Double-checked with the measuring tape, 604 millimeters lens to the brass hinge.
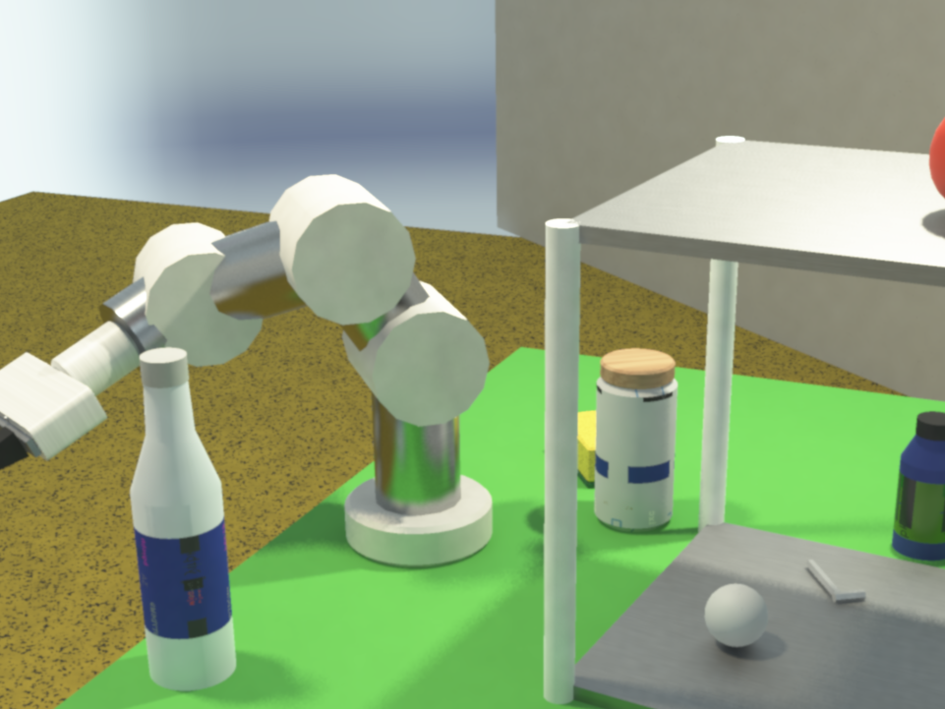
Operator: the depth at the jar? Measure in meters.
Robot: approx. 1.165 m
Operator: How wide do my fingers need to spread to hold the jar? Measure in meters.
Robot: approx. 0.063 m
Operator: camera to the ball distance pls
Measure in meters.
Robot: approx. 0.983 m
